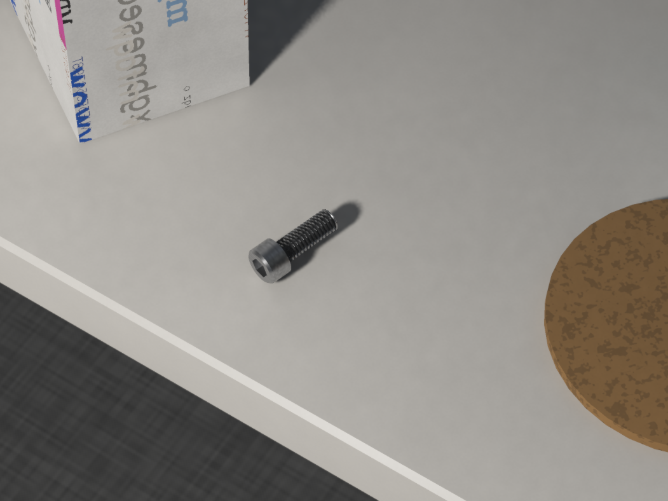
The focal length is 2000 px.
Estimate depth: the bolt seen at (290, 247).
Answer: Roughly 61.6 cm.
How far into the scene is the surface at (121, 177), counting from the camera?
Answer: The depth is 64.2 cm.
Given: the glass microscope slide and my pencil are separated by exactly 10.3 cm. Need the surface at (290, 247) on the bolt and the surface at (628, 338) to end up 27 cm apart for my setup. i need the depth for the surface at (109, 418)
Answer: About 160.5 cm from the camera.
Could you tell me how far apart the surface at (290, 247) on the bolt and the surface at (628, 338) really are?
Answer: They're about 10.7 cm apart.
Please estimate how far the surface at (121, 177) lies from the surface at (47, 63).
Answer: Roughly 4.7 cm in a straight line.
